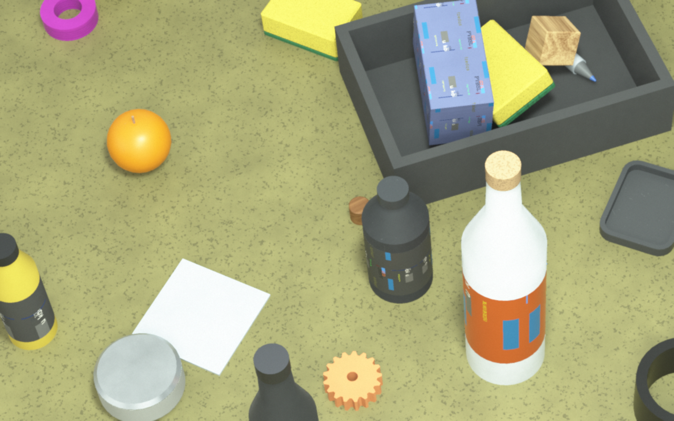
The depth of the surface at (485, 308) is 1.7 metres.
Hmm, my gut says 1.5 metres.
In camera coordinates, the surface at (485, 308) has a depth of 1.7 metres.
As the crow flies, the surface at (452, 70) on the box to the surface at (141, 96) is 0.36 metres.
